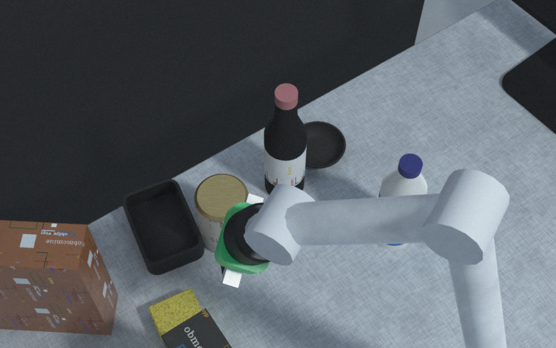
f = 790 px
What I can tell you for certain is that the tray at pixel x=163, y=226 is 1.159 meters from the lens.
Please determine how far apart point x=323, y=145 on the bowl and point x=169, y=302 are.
~0.351 meters
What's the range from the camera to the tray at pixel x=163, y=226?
1.159 meters
